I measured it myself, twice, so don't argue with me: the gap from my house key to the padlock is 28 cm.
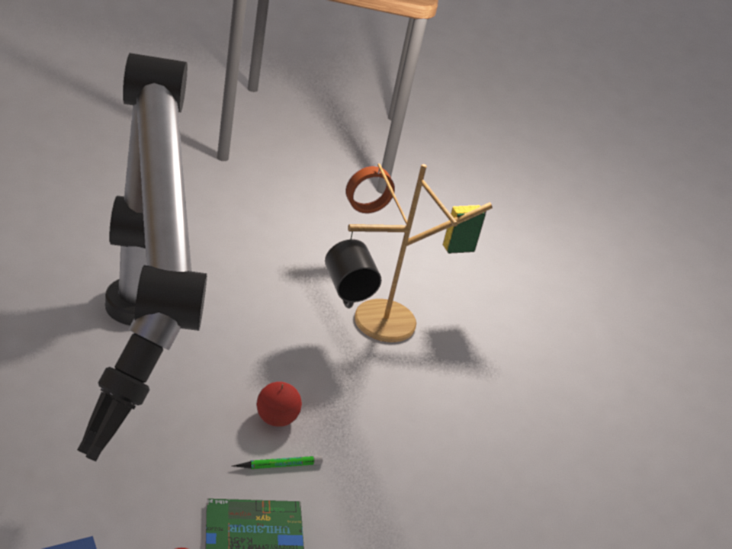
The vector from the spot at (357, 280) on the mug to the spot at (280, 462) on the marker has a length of 38 cm.
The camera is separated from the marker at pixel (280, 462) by 154 cm.
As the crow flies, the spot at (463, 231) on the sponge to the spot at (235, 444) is 58 cm.
